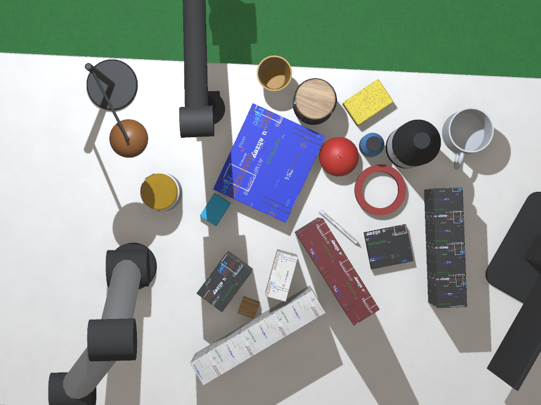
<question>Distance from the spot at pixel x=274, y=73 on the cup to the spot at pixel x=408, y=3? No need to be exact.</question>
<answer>Somewhere around 1 m.</answer>
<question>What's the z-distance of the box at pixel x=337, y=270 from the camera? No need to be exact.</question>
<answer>2.7 m or so.</answer>
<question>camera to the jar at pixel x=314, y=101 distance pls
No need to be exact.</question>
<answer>The jar at pixel x=314, y=101 sits about 2.8 m away.</answer>
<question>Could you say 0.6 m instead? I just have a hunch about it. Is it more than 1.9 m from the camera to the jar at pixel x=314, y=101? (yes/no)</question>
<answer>Yes</answer>
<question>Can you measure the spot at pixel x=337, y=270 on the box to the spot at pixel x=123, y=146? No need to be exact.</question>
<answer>It's about 0.5 m.</answer>
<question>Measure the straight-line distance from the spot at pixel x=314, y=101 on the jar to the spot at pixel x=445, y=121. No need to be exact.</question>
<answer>Looks like 0.3 m.</answer>
